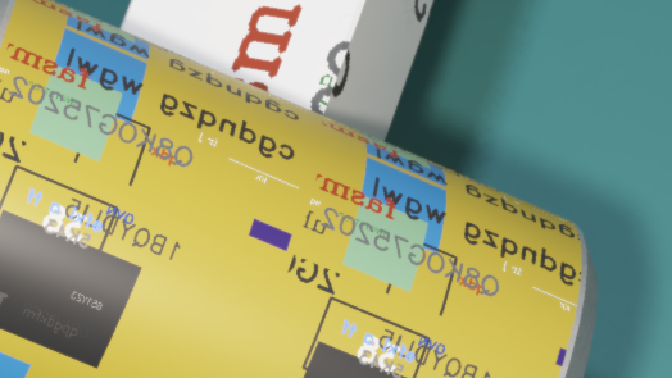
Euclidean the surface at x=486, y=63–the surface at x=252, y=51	155 mm
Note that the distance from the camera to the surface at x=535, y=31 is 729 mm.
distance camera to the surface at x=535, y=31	729 mm
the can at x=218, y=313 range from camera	499 mm
